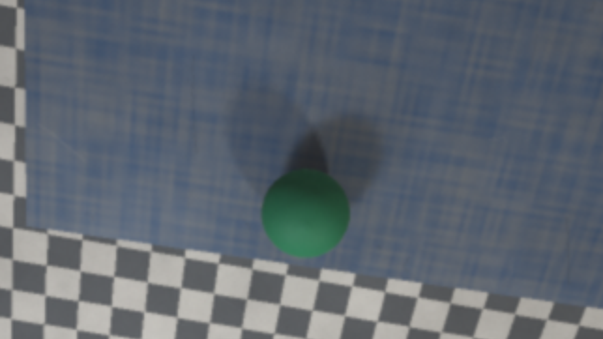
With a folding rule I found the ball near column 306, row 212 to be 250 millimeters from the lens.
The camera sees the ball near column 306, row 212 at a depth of 250 millimeters.
